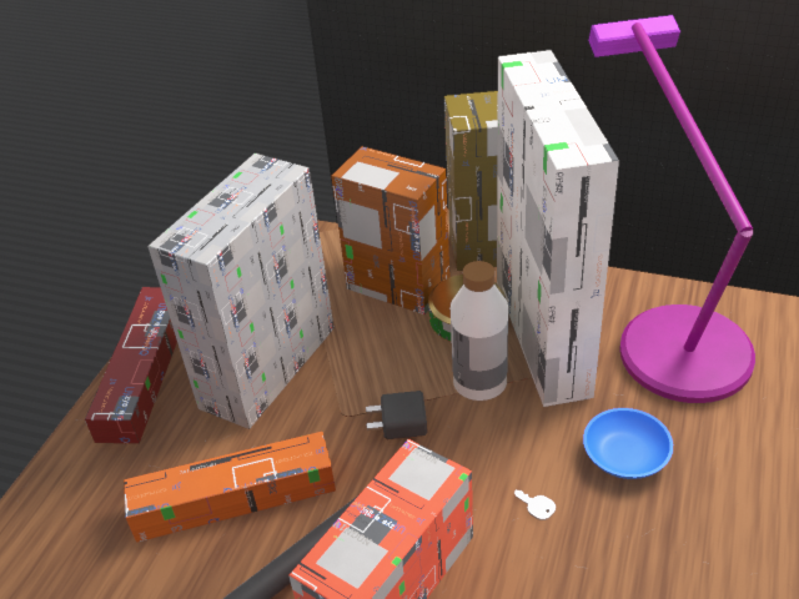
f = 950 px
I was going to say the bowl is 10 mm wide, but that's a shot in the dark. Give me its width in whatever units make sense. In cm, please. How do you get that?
Depth ≈ 90.5 cm
Endpoints: (584, 443), (672, 443)
Apparent size = 672 − 584 = 88 px
Physical size = depth × apparent size ÷ focal length = 90.5 × 88 ÷ 950 = 8.4 cm
